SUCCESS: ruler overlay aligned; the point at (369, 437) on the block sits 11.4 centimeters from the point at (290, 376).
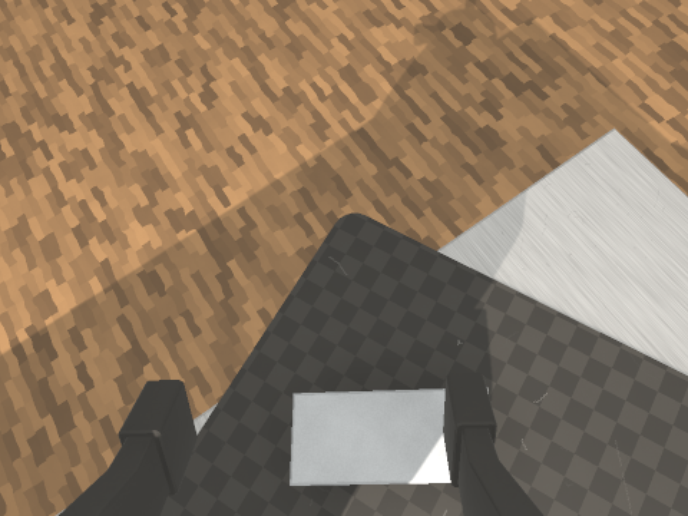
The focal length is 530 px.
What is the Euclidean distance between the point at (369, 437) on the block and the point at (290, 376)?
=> 11.4 centimeters
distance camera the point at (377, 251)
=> It's 45.9 centimeters away.
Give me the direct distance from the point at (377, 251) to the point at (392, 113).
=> I get 145.7 centimeters.
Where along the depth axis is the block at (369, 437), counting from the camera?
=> The depth is 33.7 centimeters.
